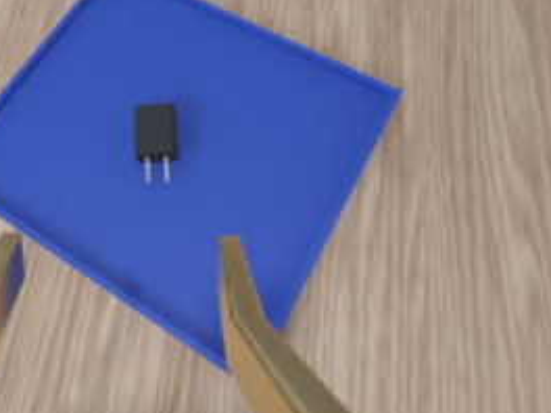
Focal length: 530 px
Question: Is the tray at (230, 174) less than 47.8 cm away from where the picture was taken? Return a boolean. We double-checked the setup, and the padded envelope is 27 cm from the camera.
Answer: true

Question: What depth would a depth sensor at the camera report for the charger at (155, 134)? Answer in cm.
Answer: 35.1 cm

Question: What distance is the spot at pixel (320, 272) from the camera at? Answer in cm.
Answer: 36.3 cm

